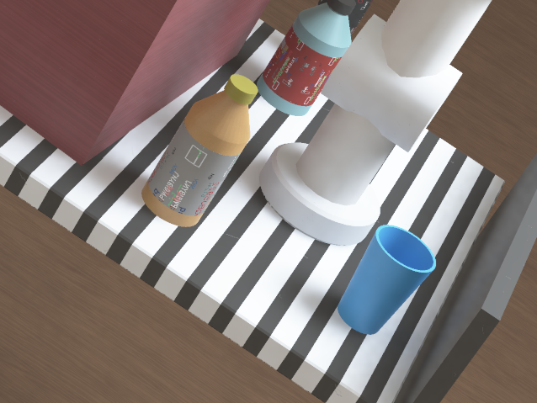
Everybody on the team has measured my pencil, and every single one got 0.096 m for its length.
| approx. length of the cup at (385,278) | 0.11 m. |
